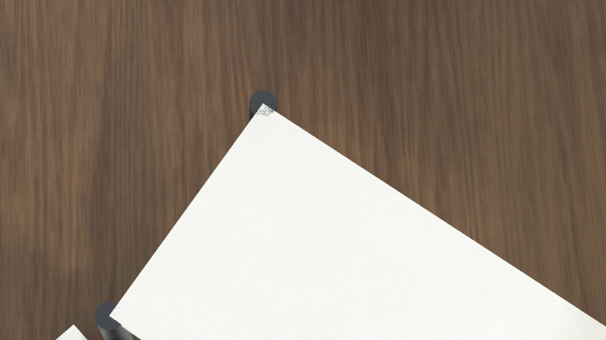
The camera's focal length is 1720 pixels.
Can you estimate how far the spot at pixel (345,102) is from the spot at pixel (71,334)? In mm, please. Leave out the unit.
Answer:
270
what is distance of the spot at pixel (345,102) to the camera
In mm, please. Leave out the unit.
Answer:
1292
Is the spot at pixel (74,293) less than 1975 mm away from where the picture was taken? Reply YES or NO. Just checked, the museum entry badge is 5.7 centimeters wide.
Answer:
YES
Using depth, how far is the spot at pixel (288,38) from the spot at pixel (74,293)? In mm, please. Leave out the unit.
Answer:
252
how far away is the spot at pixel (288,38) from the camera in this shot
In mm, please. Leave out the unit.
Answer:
1305
